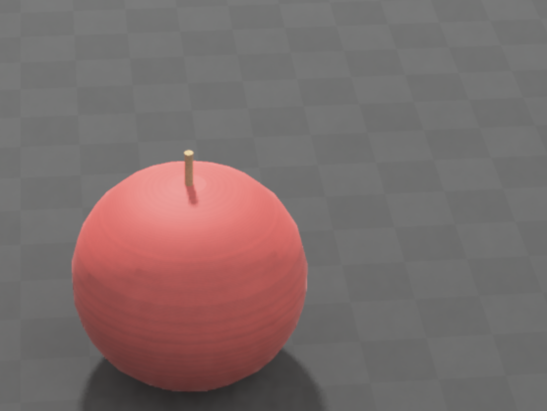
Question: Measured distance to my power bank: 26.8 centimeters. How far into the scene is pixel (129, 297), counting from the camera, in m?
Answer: around 0.531 metres

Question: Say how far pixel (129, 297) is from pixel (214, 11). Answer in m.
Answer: around 0.259 metres

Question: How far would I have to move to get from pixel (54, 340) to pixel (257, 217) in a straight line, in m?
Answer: around 0.085 metres

